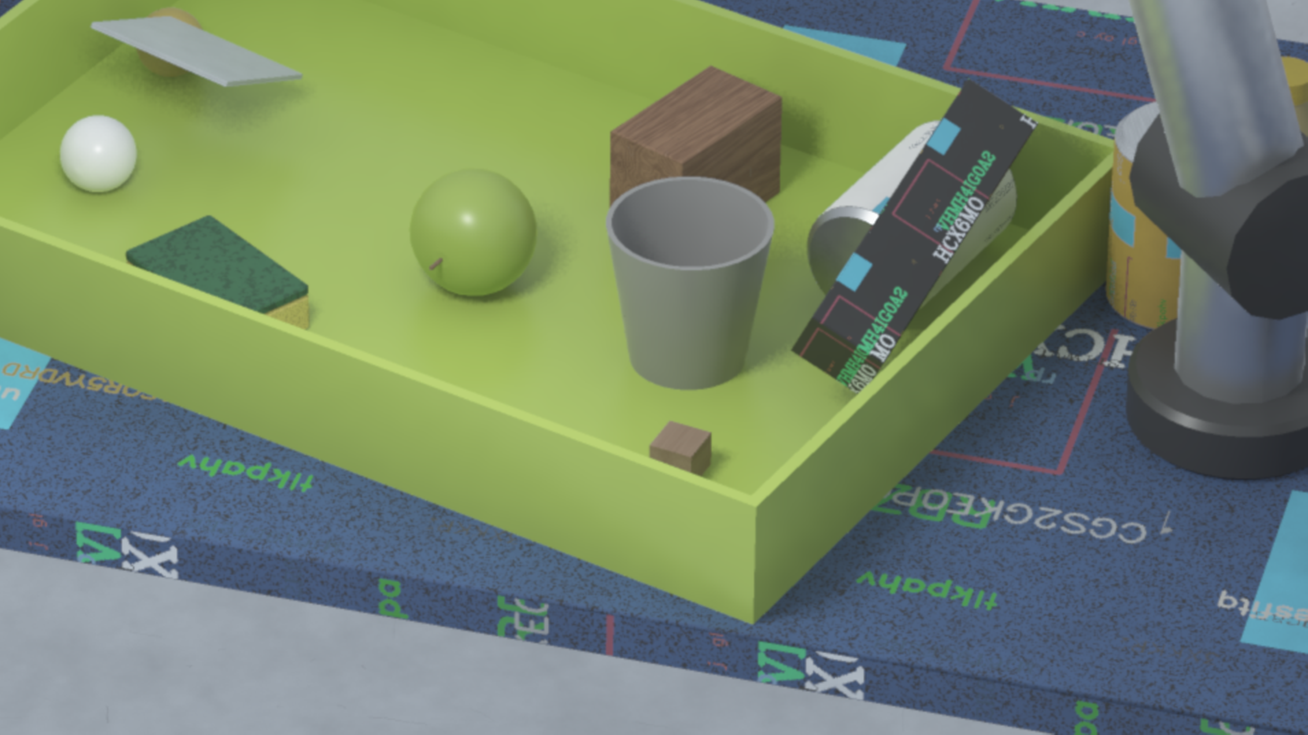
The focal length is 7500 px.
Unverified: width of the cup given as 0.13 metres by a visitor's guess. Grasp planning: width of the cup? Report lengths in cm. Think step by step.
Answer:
Distance: about 401.1 cm
Endpoints: (612, 266), (759, 298)
Size in pixels = sqrt((759 - 612)^2 + (298 - 266)^2) = 150 px
Real size = distance * size in pixels / focal length = 401.1 * 150 / 7500 = 8.0 cm
